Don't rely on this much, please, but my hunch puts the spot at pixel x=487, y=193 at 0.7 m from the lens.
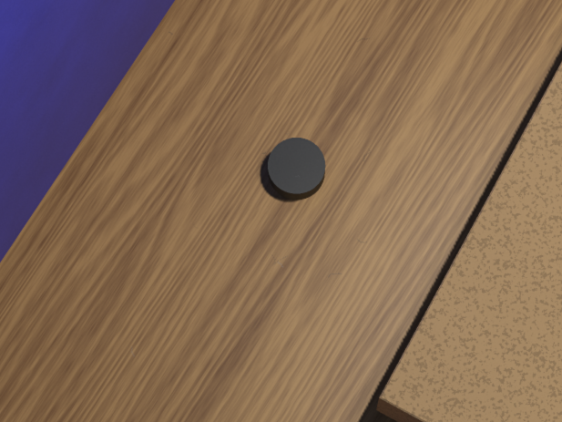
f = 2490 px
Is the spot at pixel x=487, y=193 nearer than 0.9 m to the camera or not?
No.
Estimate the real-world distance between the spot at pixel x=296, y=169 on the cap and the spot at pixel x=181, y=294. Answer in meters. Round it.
About 0.1 m.
